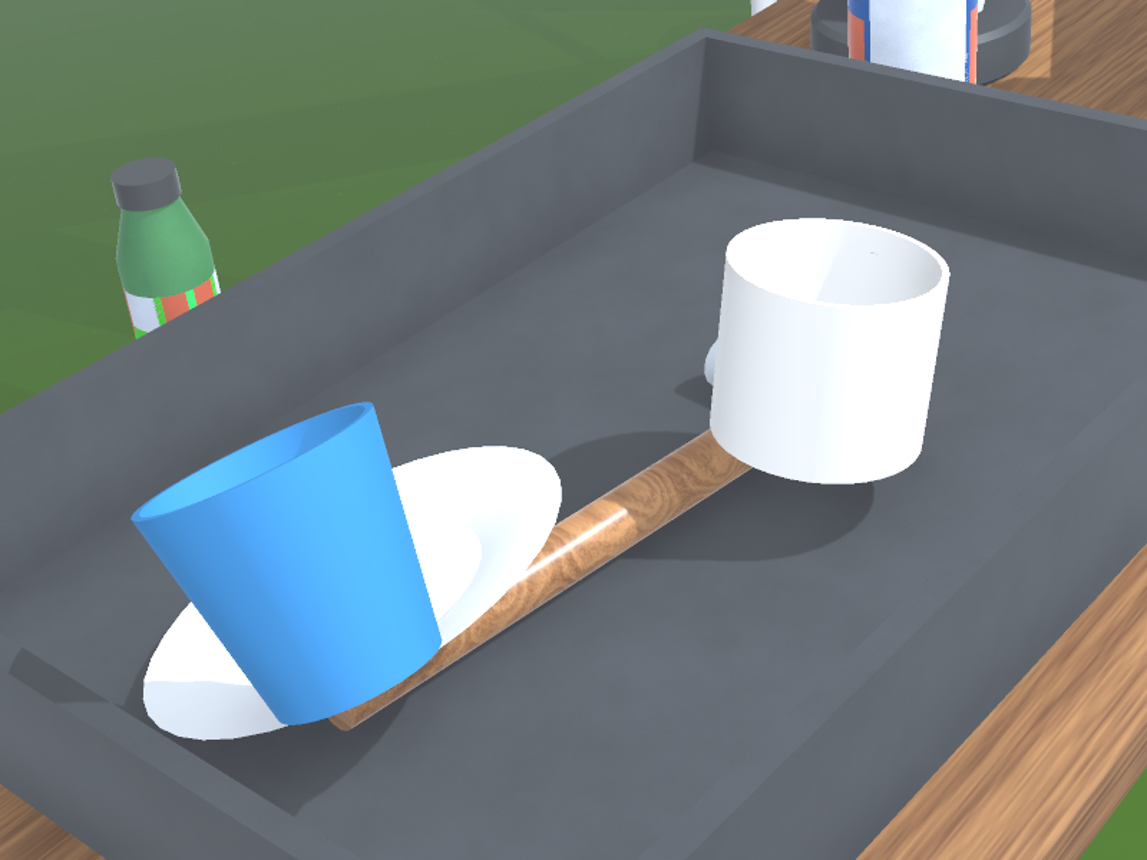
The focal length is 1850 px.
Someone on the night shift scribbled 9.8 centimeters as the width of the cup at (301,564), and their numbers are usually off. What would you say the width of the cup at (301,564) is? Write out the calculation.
Depth ≈ 62.7 cm
Opposite edges: (207, 623), (407, 523)
Size in the image = sqrt((407 - 207)^2 + (623 - 523)^2) = 224 px
Physical size = depth * size in the image / focal length = 62.7 * 224 / 1850 = 7.6 cm
